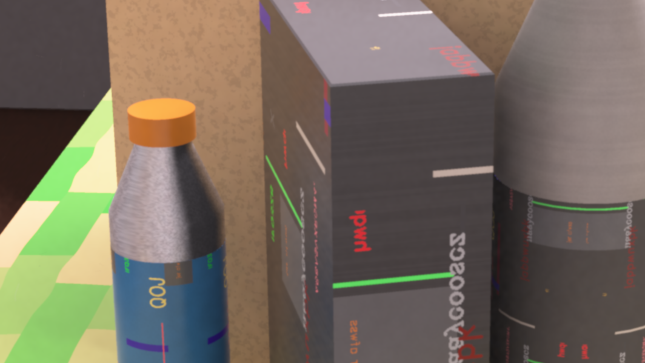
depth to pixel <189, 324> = 31 inches.
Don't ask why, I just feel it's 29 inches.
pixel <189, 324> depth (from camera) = 31 inches.
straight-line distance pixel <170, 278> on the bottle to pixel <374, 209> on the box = 6 inches.
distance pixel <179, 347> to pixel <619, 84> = 10 inches.
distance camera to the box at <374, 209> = 26 inches.
